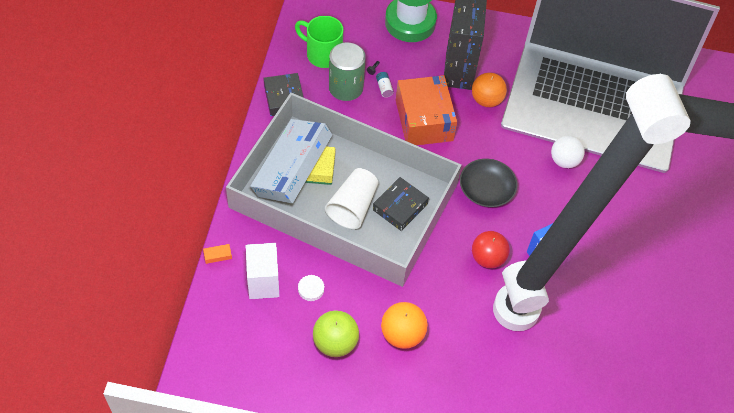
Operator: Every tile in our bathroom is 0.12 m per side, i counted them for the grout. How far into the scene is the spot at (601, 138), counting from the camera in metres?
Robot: about 2.1 m
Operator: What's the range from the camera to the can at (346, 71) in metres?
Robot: about 2.05 m
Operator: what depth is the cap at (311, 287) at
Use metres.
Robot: about 1.89 m
